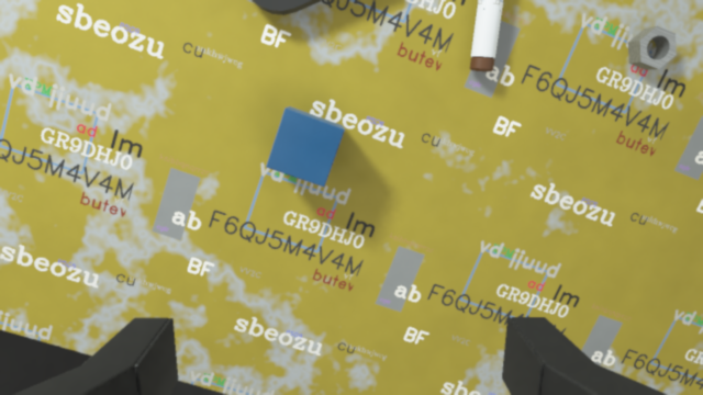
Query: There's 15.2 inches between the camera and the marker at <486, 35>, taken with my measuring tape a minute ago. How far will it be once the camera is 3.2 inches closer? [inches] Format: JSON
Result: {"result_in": 12}
